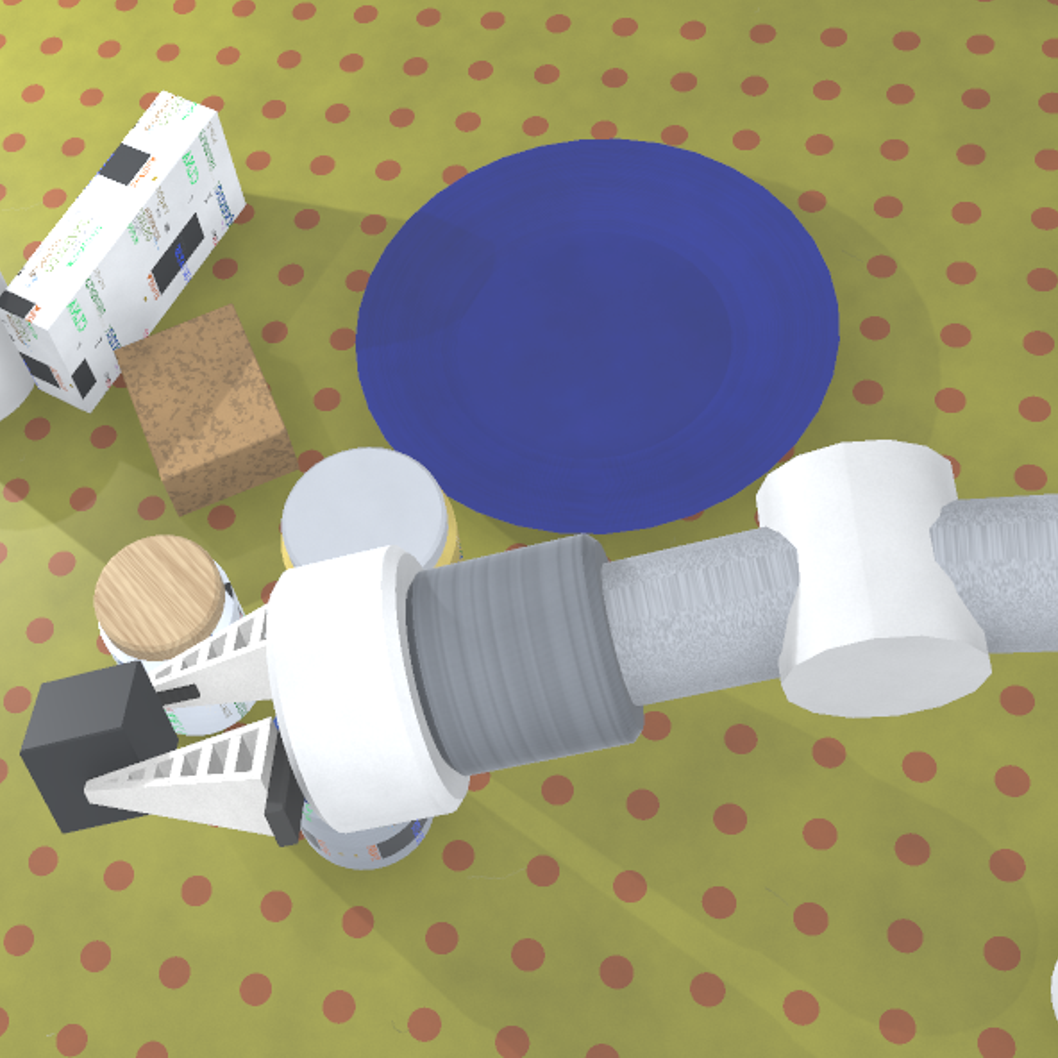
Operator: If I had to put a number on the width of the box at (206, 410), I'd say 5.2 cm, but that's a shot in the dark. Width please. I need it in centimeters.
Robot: roughly 7.3 cm
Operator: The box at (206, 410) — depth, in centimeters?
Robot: 101.4 cm or so.
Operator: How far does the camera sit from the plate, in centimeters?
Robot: About 103.5 cm.
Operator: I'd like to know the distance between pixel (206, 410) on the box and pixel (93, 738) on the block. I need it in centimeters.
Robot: Around 48.4 cm.
